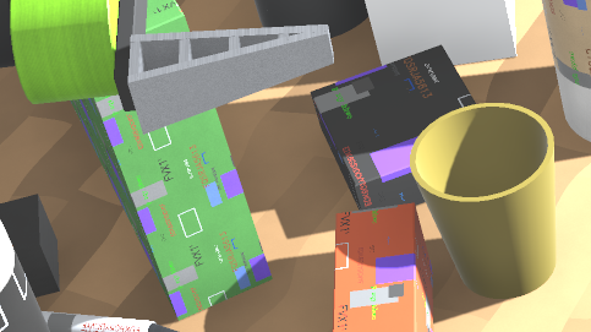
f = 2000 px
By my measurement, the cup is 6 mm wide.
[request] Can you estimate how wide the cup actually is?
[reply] It looks closer to 6 centimeters, so I'd double-check that 6 mm.
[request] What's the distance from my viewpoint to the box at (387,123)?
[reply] Around 108 centimeters
